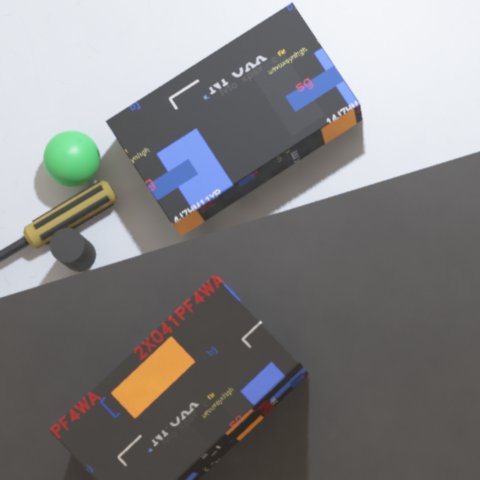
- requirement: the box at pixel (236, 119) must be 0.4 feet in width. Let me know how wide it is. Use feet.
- 0.3 feet
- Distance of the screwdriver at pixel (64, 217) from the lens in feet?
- 5 feet
